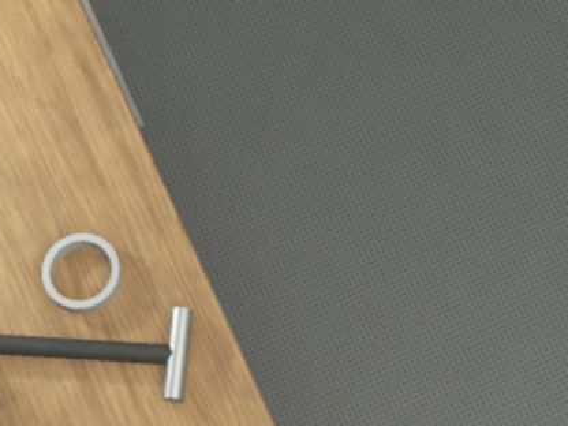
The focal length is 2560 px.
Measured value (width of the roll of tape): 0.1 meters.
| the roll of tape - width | 0.1 meters |
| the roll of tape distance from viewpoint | 3.32 meters |
